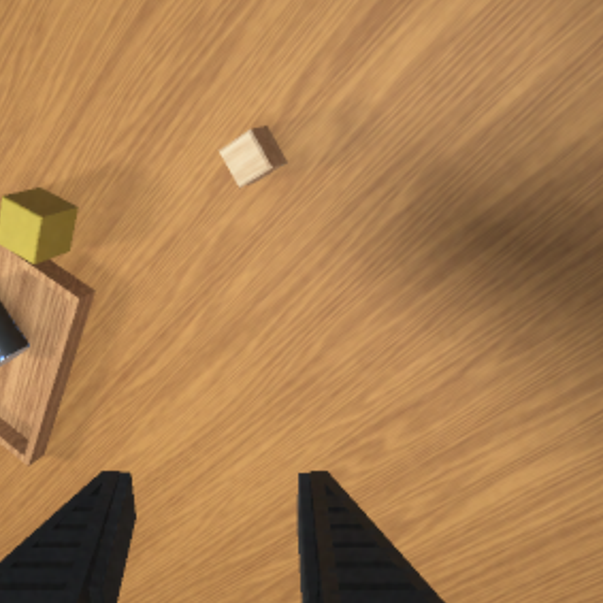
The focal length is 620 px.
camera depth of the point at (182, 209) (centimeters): 38.8
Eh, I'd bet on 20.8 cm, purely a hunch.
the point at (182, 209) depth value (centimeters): 38.8
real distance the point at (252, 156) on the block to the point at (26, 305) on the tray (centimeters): 24.5
